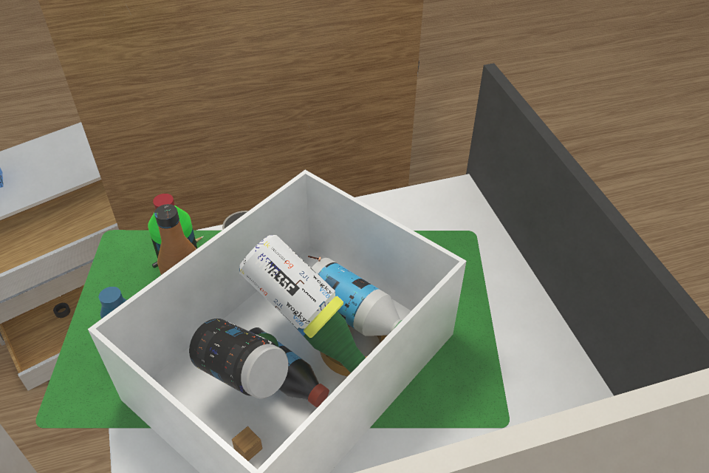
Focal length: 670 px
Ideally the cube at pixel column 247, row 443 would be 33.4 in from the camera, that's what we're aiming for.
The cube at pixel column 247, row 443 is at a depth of 34.7 in.
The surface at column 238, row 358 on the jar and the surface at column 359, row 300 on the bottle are 8.4 in apart.
